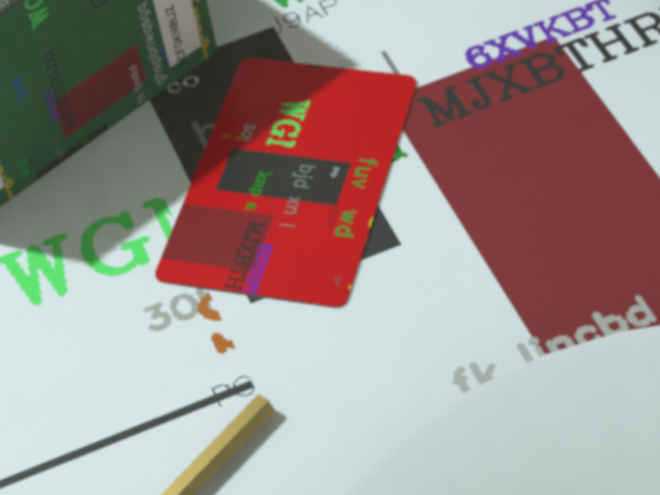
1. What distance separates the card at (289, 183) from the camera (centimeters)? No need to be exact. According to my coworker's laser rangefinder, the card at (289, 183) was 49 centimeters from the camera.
49 centimeters
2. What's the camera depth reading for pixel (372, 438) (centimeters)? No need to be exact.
around 43 centimeters
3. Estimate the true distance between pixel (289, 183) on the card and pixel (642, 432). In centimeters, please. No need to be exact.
around 13 centimeters
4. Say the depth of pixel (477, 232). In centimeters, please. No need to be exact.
around 47 centimeters
